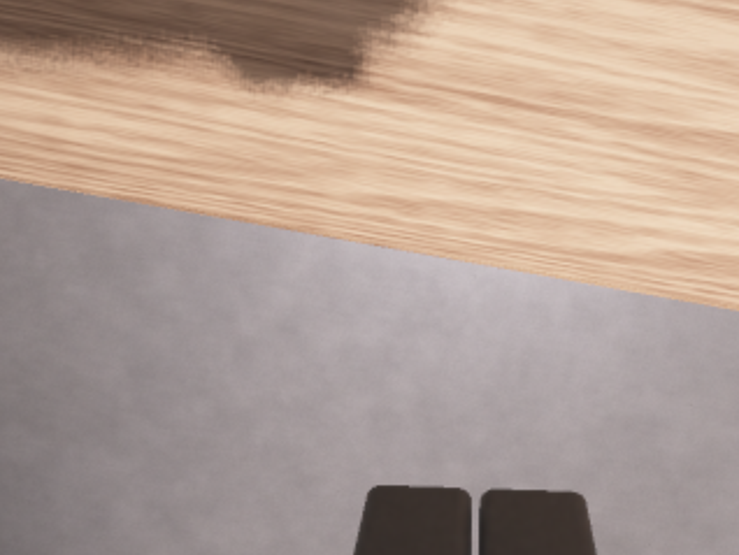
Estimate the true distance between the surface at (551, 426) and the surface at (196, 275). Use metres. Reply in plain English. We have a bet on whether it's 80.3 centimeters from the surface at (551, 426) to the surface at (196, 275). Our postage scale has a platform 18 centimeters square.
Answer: My estimate is 0.541 meters.
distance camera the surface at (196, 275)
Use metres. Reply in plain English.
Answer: Around 1.142 meters.
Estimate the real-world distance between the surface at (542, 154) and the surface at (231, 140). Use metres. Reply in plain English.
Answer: roughly 0.095 meters
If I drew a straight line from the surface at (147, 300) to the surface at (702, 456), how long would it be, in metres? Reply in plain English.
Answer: My estimate is 0.815 meters.
